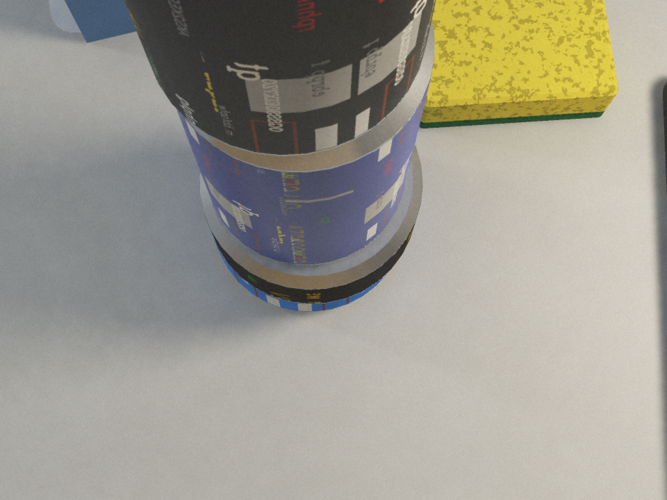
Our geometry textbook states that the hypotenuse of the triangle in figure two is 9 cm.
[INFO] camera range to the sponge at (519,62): 42 cm
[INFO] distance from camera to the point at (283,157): 25 cm
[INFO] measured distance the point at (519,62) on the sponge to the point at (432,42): 17 cm
